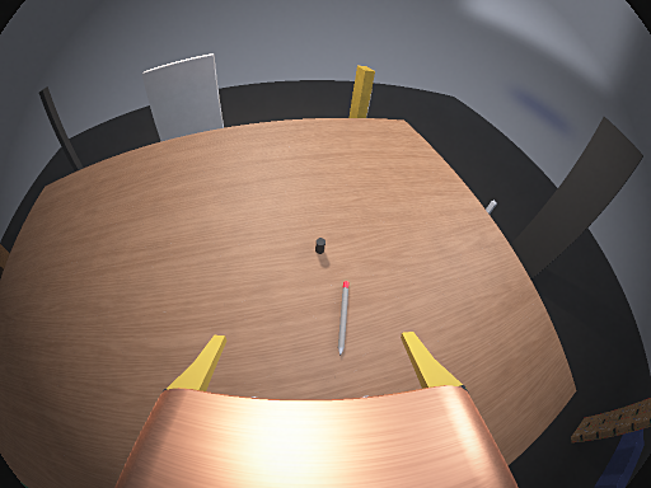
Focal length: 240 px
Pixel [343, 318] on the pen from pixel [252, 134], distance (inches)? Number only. 27.3
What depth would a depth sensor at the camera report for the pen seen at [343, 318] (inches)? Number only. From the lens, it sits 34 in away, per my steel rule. 34
